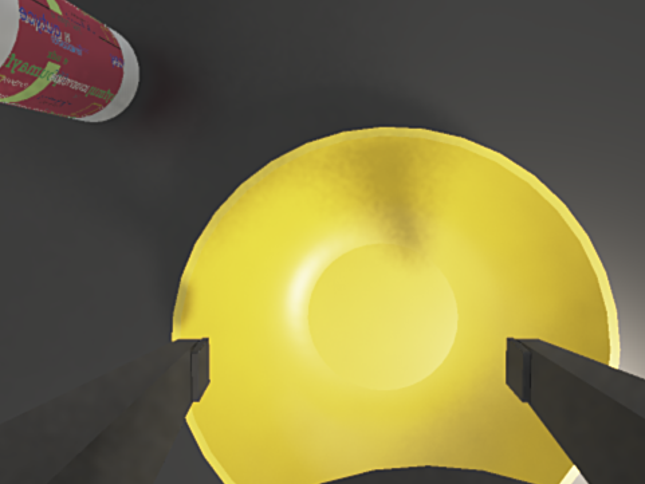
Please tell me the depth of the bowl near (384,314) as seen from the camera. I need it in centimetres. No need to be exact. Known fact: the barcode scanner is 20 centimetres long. Approximately 23 centimetres
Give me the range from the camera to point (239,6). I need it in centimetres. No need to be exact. Approximately 22 centimetres
